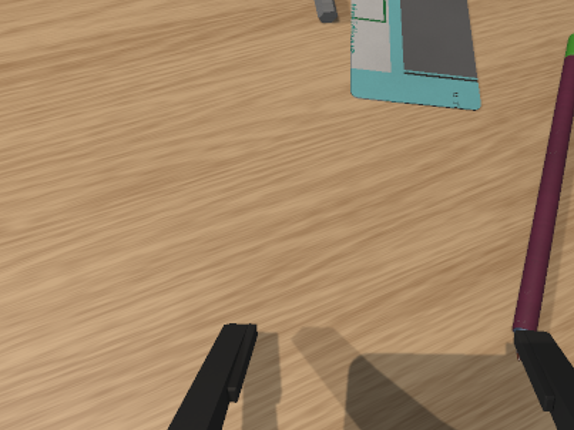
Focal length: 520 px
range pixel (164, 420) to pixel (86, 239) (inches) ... 2.4
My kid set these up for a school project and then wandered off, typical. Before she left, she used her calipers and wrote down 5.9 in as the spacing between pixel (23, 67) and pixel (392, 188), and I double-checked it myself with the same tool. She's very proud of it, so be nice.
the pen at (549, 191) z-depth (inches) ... 7.7
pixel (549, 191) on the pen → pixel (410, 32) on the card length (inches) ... 3.7
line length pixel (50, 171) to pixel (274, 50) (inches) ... 3.9
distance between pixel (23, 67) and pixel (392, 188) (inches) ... 5.9
